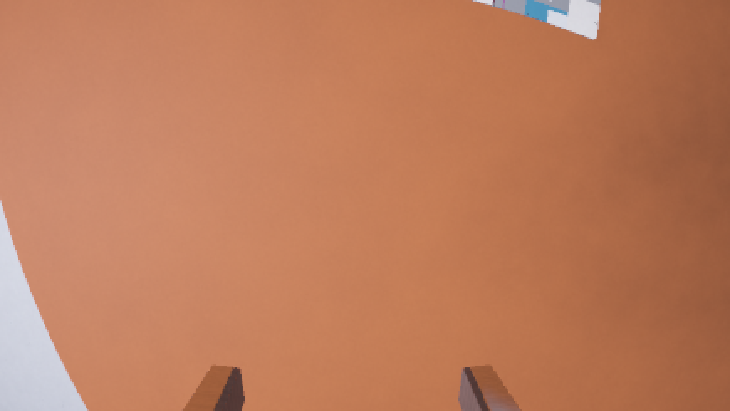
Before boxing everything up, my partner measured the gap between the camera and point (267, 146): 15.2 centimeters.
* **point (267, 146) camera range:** 15.2 centimeters
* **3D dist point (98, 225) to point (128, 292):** 3.2 centimeters
